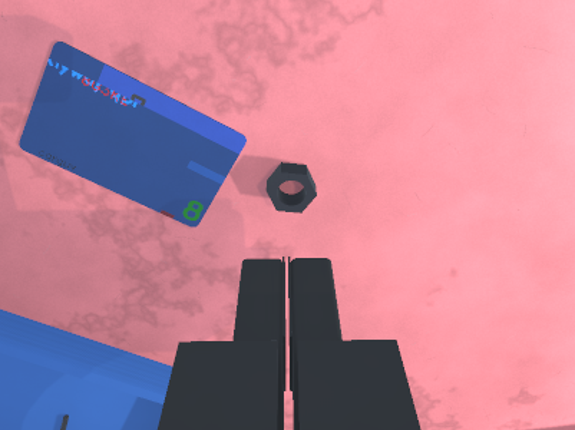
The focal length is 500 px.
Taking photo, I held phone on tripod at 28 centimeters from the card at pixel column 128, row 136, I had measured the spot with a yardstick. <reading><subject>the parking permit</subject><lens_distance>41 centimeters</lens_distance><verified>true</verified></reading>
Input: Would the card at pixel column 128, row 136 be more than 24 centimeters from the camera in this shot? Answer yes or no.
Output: Yes.
